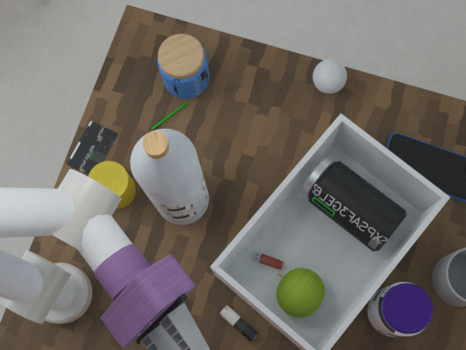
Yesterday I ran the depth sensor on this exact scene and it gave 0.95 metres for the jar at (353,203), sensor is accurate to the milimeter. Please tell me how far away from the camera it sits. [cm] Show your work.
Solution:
Depth = 95.0 cm (as stated)
So the depth is 95.0 cm.
